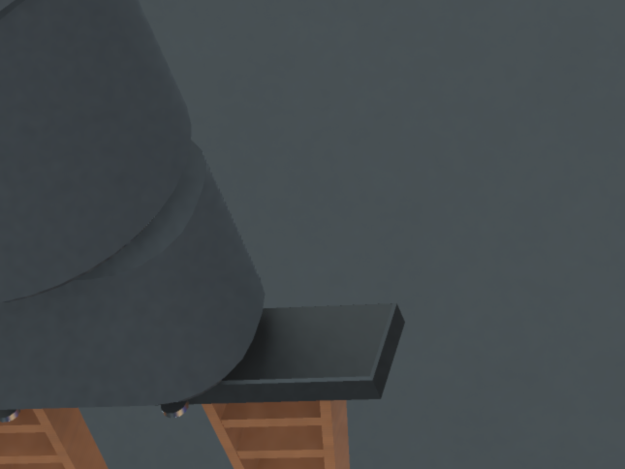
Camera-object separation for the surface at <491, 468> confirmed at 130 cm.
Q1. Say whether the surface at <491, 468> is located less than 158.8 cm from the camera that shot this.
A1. Yep

